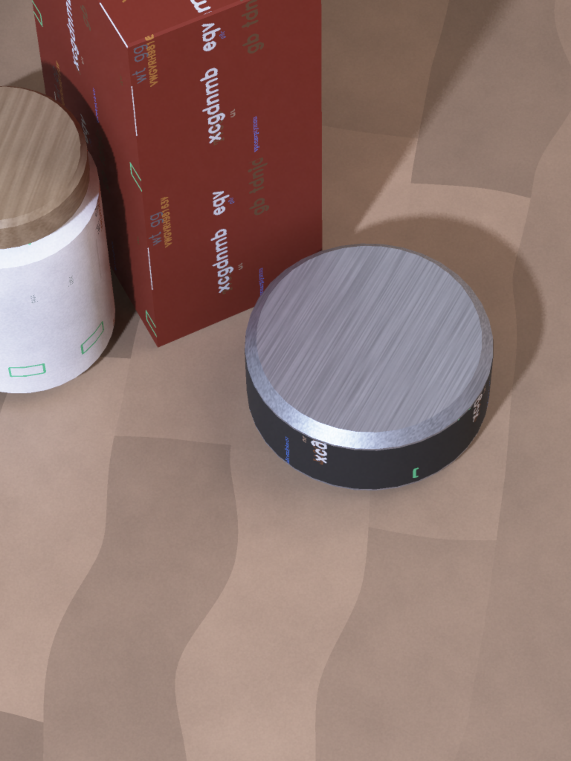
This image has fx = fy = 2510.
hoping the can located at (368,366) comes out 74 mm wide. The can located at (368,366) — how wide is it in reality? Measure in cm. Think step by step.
Depth ≈ 85.2 cm
Endpoints: (245, 367), (491, 367)
Size in pixels = 491 - 245 = 246 px
True size = depth · size in pixels / focal length = 85.2 · 246 / 2510 = 8.4 cm
